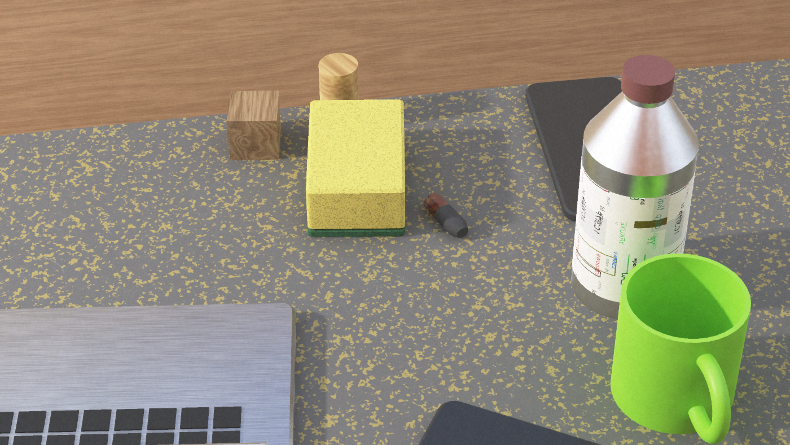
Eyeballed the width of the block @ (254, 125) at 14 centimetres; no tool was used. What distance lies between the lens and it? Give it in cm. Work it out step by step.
Actual size ≈ 3.7 cm
Edge pixels: (227, 125), (280, 124)
Apparent size = sqrt((280 - 227)^2 + (125 - 124)^2) = 53 px
Focal length ≈ 1710 px
Distance = focal length * actual size / apparent size = 1710 * 3.7 / 53 = 119.4 cm
